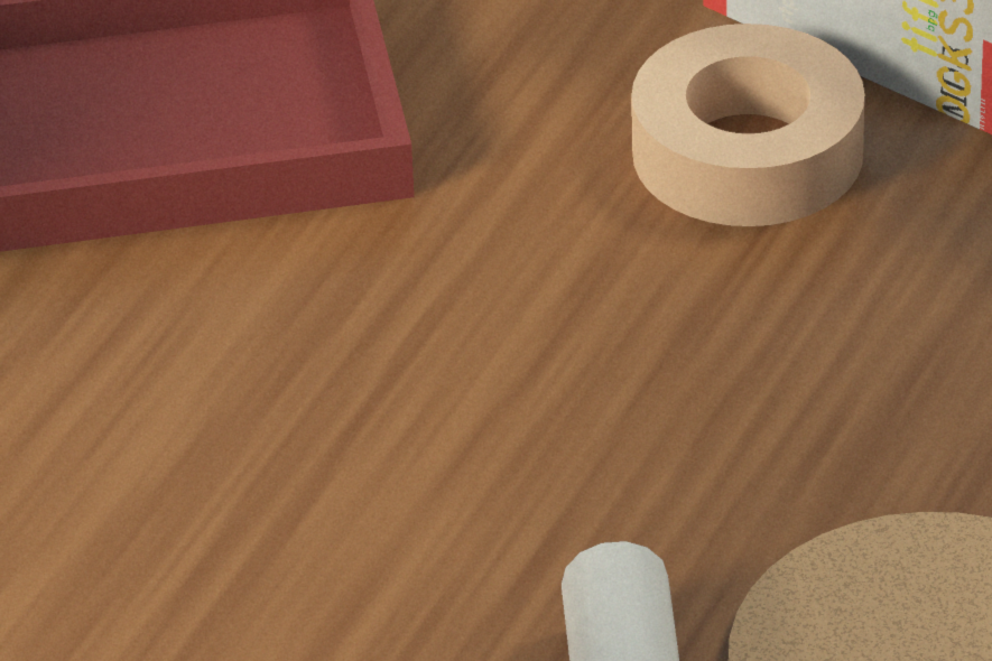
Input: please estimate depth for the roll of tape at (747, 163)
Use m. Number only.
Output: 1.42
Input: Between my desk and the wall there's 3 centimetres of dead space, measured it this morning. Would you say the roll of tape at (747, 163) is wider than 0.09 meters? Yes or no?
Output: no
